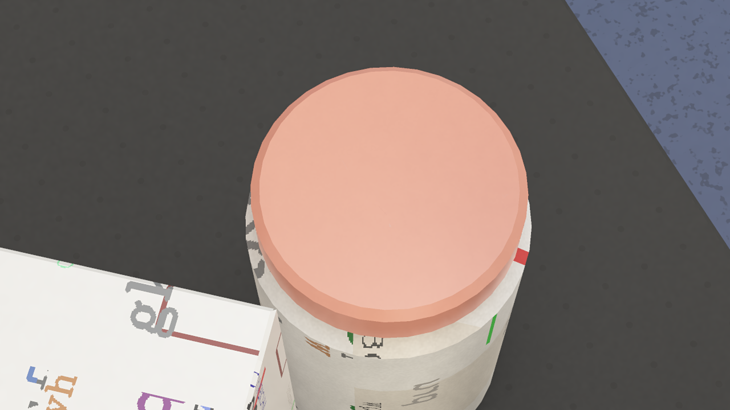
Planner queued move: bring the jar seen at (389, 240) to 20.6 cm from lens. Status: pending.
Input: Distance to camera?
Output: It's roughly 29.4 cm from the lens.
